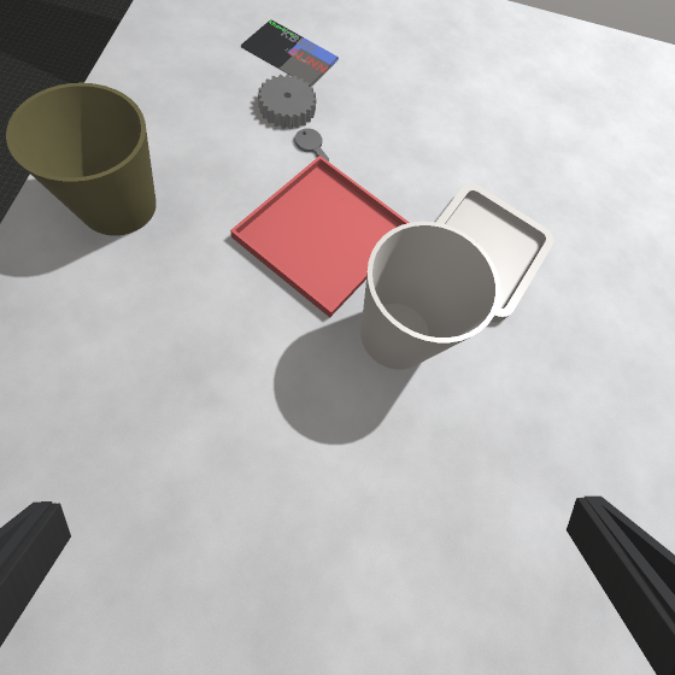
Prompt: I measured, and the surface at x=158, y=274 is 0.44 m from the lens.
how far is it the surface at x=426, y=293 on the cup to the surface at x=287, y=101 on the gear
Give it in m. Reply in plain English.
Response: The vector from the surface at x=426, y=293 on the cup to the surface at x=287, y=101 on the gear has a length of 0.298 m.

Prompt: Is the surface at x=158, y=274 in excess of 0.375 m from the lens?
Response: yep

